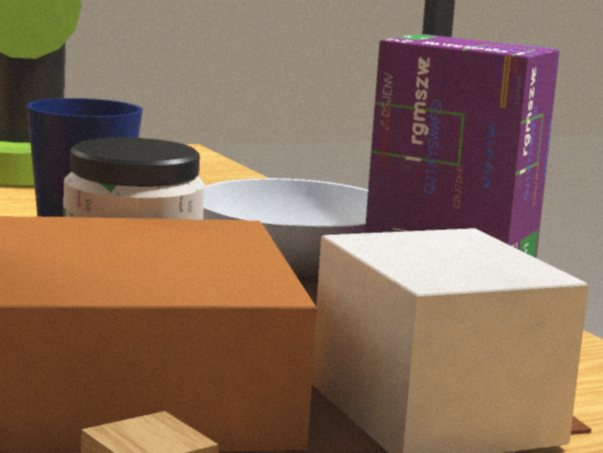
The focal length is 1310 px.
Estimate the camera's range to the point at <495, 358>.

0.609 metres

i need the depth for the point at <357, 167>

5.47 metres

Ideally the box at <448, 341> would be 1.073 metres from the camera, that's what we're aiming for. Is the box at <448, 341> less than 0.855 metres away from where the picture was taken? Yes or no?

yes

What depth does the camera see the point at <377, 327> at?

0.621 metres

